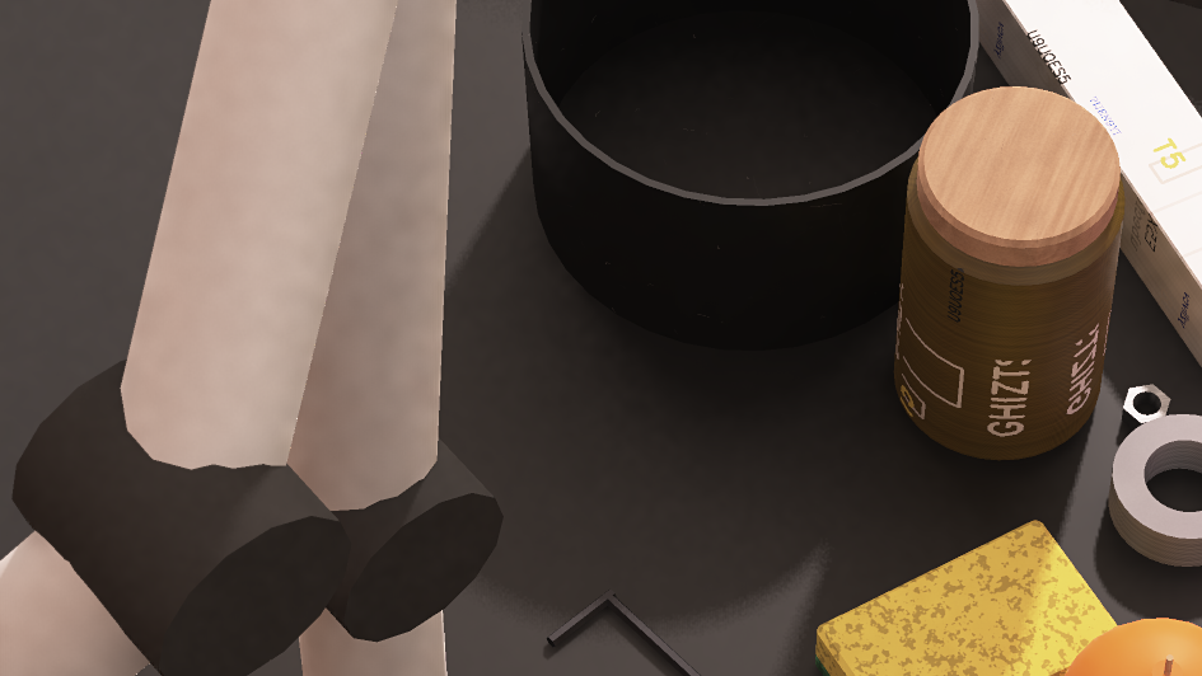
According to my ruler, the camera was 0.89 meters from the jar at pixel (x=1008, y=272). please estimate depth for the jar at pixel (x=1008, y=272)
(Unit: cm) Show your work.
Depth ≈ 89.0 cm, as given
So the depth is 89.0 cm.
